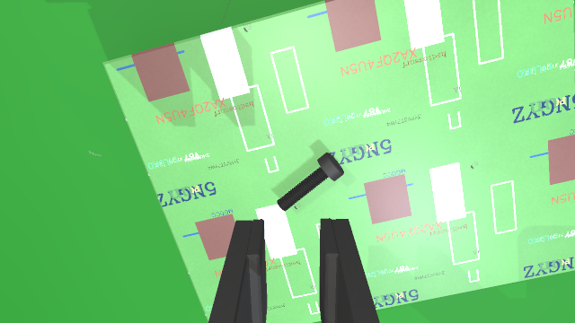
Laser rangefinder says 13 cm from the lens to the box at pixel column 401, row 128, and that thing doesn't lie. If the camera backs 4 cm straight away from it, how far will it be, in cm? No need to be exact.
17 cm
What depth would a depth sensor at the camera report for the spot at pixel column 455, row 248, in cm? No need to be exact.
14 cm
